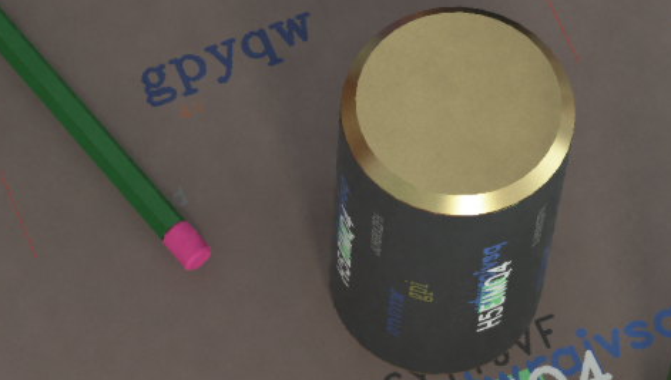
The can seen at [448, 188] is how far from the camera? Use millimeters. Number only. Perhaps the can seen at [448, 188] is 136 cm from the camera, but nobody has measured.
1028
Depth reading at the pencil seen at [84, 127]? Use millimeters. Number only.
1158
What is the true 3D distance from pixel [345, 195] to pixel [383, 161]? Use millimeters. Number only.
37
